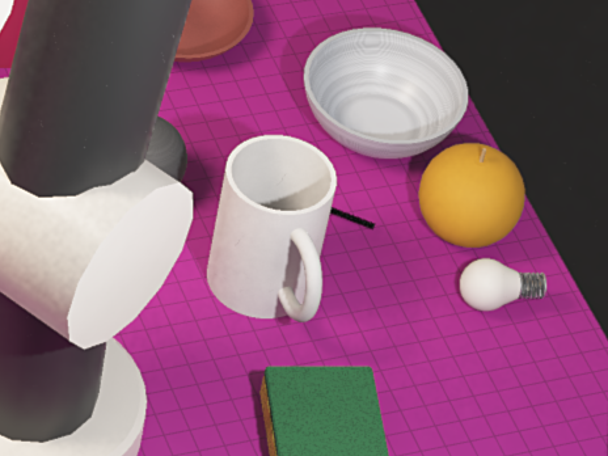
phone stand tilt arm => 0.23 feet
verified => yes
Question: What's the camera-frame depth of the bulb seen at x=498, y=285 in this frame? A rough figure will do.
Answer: 6 feet

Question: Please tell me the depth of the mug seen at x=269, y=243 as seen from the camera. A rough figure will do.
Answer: 6 feet

